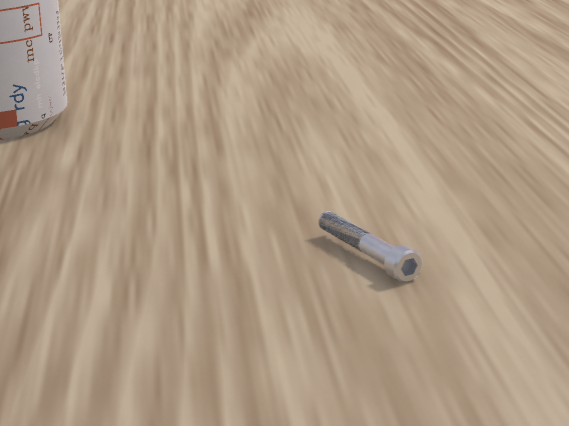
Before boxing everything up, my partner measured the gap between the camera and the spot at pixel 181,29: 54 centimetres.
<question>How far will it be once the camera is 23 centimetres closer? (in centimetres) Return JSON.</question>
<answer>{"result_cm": 31}</answer>
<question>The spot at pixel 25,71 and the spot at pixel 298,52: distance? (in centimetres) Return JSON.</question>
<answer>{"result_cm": 14.3}</answer>
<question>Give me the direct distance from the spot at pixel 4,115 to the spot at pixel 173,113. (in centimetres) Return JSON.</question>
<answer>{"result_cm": 5.8}</answer>
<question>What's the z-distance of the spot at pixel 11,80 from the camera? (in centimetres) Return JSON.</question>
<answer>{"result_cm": 37.3}</answer>
